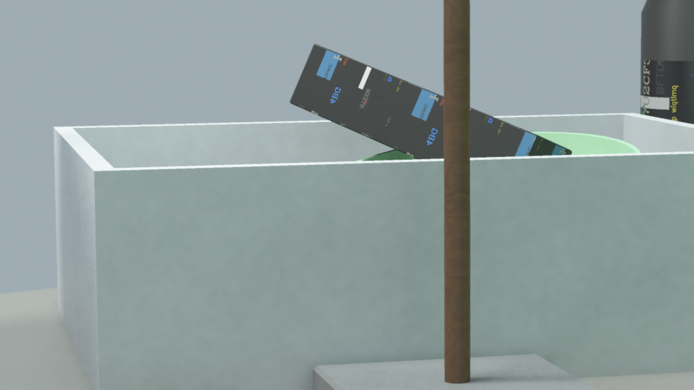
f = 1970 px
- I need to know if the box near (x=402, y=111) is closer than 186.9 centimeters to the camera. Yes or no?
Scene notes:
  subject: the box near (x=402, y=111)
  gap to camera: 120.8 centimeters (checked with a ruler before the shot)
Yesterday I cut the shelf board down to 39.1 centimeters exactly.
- Yes
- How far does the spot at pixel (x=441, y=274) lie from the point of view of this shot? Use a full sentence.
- The camera is separated from the spot at pixel (x=441, y=274) by 104.1 centimeters.
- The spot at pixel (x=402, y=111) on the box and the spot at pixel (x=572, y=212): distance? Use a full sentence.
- The direct distance between the spot at pixel (x=402, y=111) on the box and the spot at pixel (x=572, y=212) works out to 18.7 centimeters.
